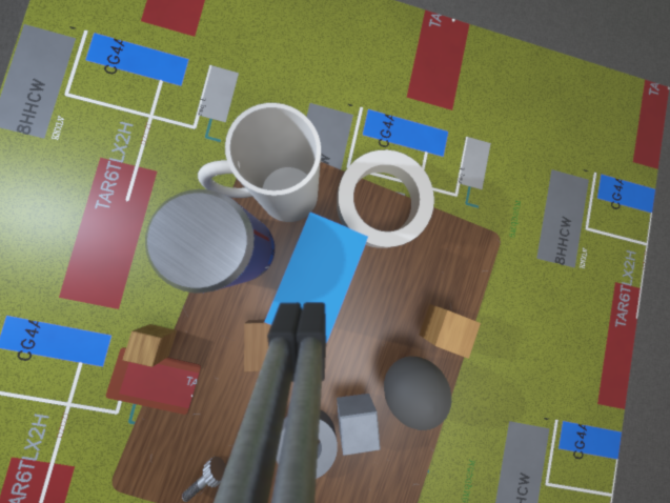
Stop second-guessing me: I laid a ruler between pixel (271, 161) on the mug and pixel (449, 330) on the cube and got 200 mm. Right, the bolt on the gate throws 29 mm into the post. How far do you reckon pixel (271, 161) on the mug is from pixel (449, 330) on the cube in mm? 200 mm
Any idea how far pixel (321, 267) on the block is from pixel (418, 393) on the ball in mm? 114 mm
